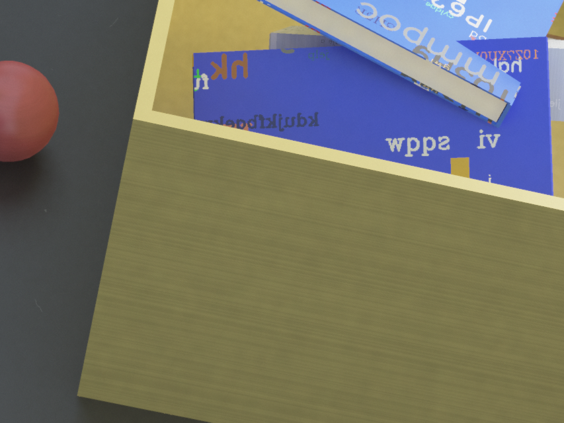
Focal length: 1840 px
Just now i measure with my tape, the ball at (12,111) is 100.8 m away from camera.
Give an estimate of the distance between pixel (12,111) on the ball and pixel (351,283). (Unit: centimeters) 24.6 cm
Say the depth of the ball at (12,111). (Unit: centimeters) It looks closer to 100.8 cm, so I'd double-check that 100.8 m.
